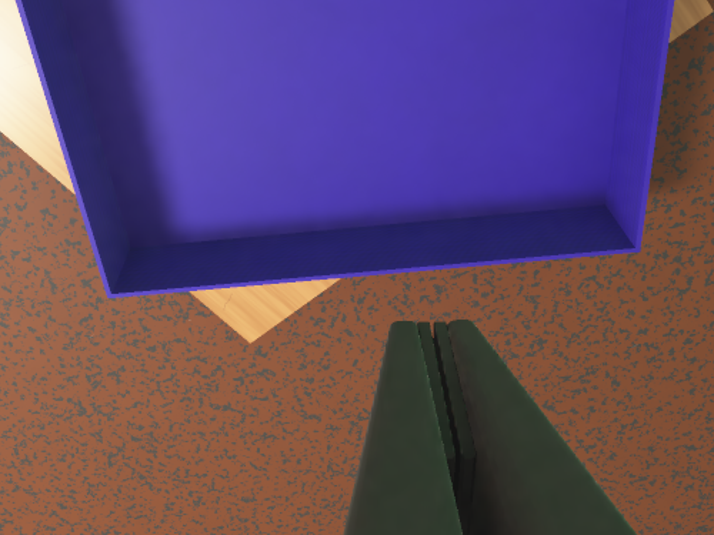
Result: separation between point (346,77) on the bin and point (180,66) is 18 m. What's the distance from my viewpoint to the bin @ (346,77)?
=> around 0.389 m
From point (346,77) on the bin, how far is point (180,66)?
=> I think there's been a mix-up: it looks like 0.087 m, not 18 m.
